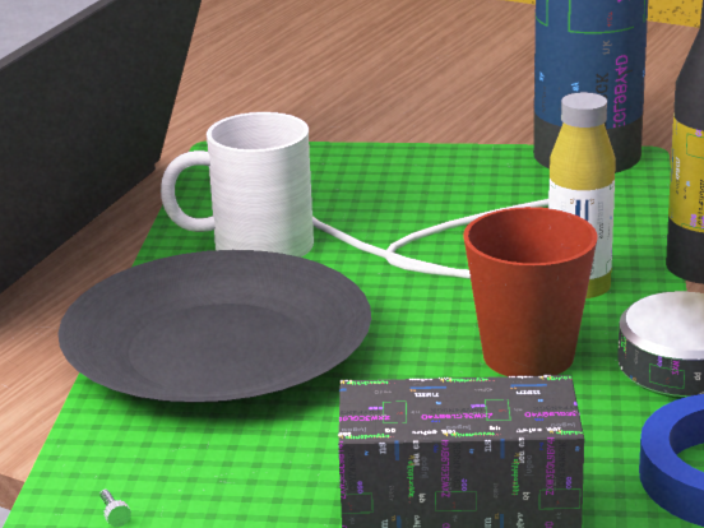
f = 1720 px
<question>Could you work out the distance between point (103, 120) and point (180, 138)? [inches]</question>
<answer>8.6 in</answer>
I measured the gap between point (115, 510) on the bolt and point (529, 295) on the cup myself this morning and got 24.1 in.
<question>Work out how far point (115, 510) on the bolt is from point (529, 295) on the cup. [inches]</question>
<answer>24.1 in</answer>
